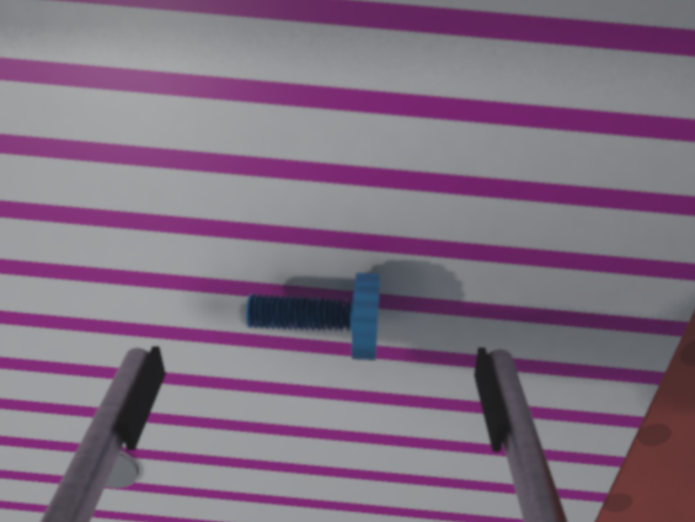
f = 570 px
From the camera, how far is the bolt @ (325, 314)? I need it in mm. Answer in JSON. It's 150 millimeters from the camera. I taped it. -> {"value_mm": 150}
